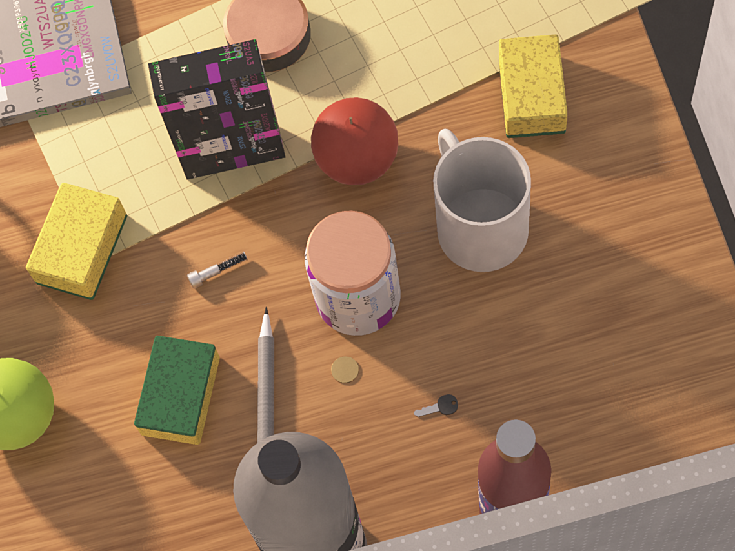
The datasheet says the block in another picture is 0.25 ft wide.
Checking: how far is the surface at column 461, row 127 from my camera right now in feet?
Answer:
5.5 ft
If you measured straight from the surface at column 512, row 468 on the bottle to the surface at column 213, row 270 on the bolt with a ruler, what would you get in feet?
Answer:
1.4 ft
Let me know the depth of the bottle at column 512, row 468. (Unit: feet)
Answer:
4.4 ft
